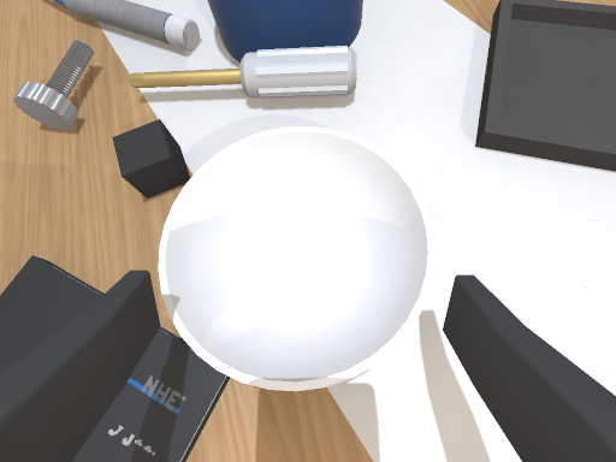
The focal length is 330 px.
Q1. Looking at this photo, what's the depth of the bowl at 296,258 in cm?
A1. 16.1

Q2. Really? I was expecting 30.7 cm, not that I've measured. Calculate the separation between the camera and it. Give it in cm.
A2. 16.1

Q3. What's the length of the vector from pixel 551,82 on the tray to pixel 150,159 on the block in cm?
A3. 22.2

